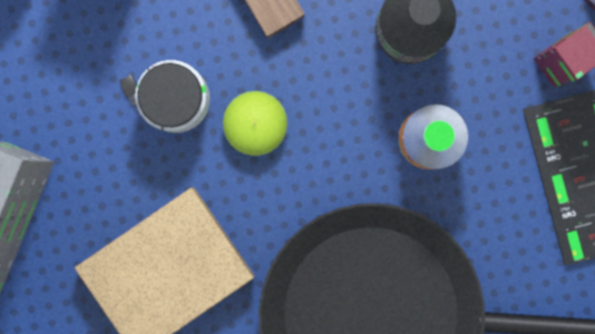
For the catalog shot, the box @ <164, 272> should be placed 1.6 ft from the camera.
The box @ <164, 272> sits 8 ft from the camera.
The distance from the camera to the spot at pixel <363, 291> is 8.1 ft.
